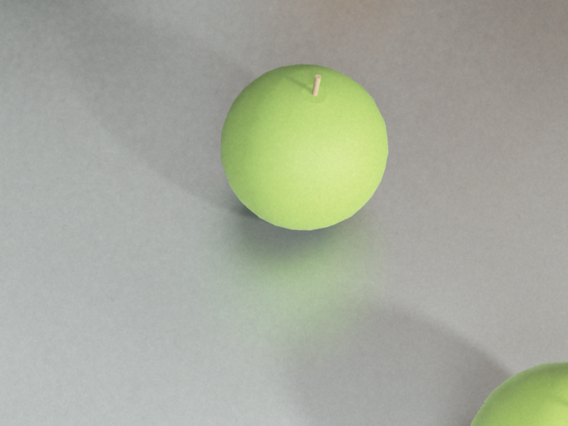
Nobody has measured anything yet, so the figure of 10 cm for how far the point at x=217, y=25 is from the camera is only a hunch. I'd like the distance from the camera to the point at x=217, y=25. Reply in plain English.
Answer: The depth at the point at x=217, y=25 is 49.1 cm.
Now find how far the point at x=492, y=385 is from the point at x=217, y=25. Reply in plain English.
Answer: A string stretched from the point at x=217, y=25 to the point at x=492, y=385 would measure 24.5 cm.
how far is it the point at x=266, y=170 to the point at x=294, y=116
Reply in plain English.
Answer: The 3D distance between the point at x=266, y=170 and the point at x=294, y=116 comes to 2.5 cm.
